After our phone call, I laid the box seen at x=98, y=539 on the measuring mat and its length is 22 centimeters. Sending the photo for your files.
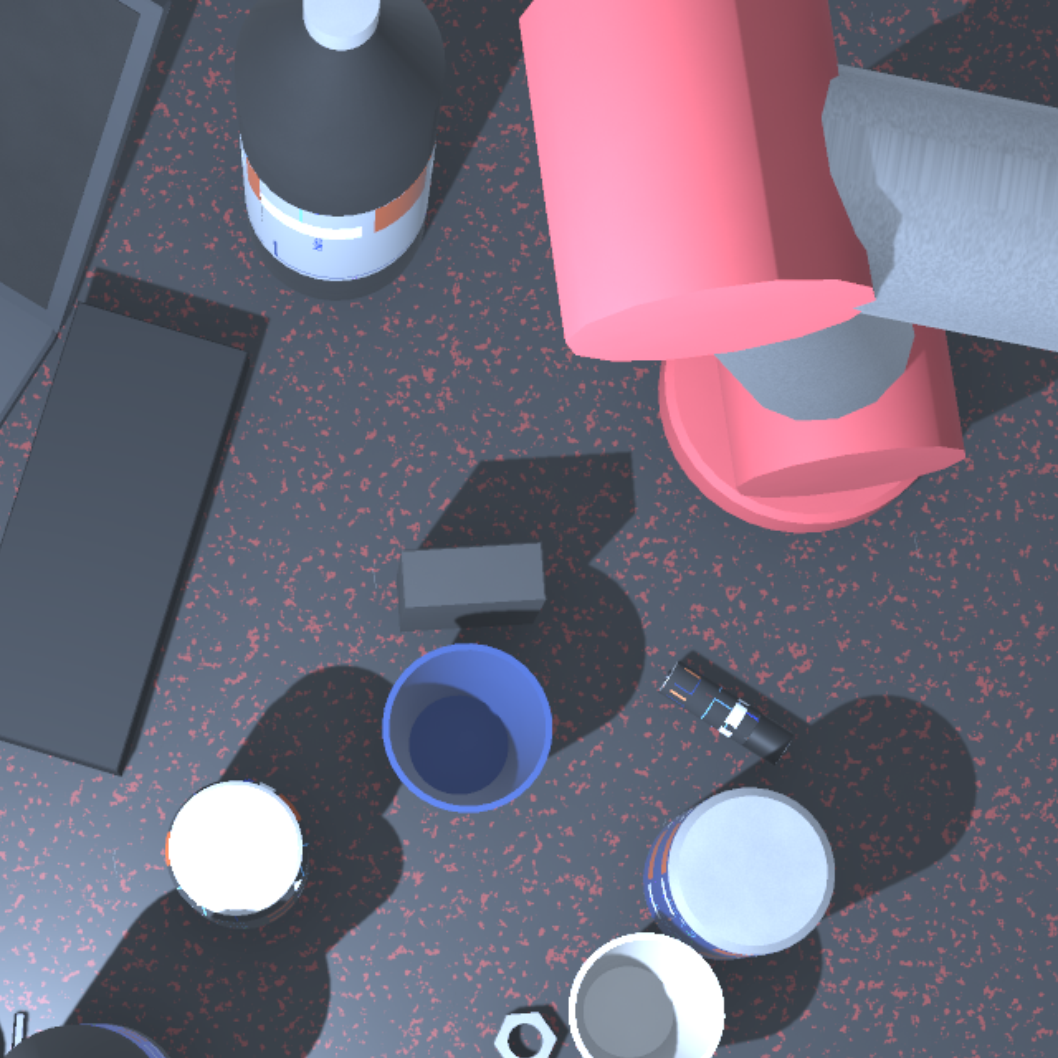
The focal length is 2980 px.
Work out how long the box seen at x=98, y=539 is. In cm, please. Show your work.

True size = 22.0 cm, as given
There's nothing to calculate: the length is 22.0 cm.
